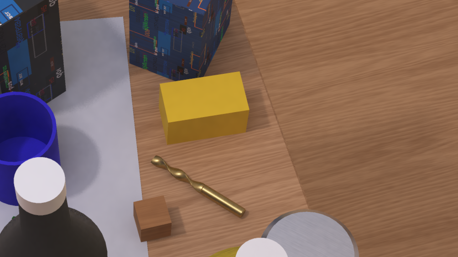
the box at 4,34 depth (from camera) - 0.993 m
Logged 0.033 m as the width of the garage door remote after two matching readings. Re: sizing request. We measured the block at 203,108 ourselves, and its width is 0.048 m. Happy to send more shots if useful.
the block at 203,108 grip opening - 0.048 m
